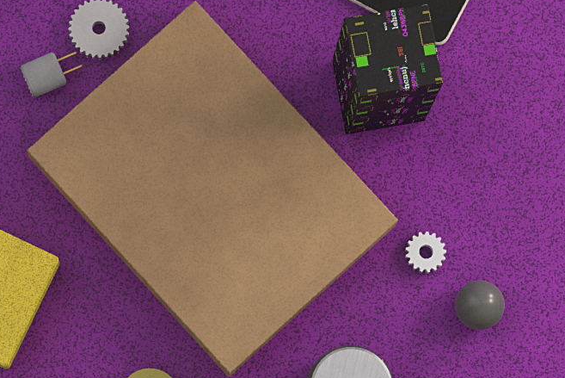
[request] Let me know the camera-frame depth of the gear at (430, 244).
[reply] 286 cm.
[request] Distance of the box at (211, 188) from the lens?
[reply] 283 cm.
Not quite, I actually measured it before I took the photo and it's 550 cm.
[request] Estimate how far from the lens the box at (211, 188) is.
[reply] 550 cm.
